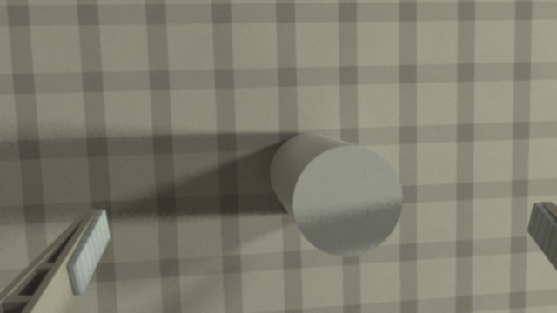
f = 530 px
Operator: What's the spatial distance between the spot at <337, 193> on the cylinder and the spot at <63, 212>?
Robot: 10.3 centimetres.
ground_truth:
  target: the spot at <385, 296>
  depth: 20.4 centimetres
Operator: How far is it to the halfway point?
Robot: 10.2 centimetres.
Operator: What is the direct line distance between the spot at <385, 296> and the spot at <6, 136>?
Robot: 15 centimetres.
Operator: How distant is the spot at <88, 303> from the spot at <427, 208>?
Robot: 13.1 centimetres.
